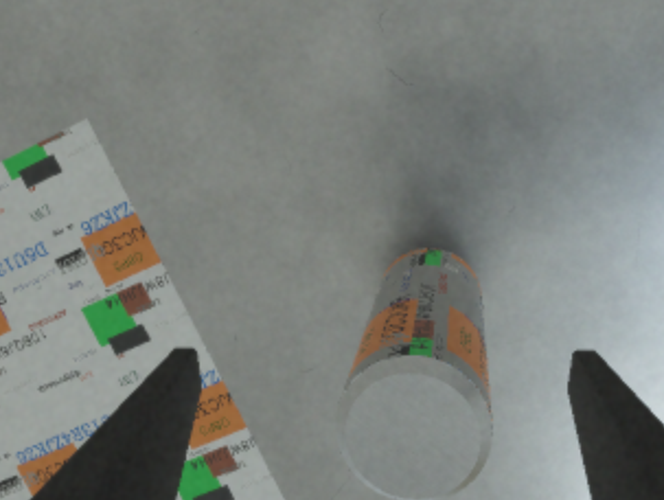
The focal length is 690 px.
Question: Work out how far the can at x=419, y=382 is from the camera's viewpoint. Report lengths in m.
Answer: Close to 0.231m.

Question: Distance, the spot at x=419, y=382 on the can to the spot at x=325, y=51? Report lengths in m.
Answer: Somewhere around 0.18m.

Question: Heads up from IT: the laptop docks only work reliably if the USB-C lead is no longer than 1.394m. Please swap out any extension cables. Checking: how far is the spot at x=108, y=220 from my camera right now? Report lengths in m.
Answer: That's 0.384m.

